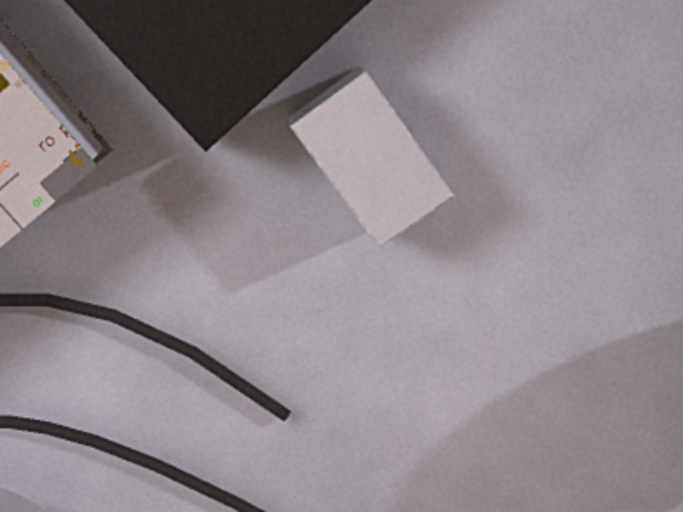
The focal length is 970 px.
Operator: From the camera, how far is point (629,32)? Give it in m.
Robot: around 0.27 m
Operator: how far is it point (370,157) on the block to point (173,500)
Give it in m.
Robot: around 0.124 m
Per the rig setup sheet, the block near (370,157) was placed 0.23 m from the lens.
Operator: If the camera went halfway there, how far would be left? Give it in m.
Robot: 0.115 m
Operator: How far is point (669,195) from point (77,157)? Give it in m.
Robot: around 0.15 m
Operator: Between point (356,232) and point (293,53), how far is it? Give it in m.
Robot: around 0.055 m
